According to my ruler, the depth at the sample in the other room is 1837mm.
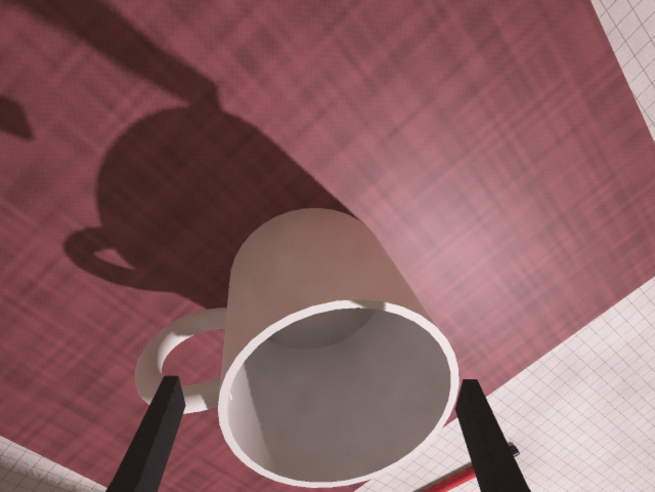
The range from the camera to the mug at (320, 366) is 228mm.
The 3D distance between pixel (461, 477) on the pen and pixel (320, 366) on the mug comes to 166mm.
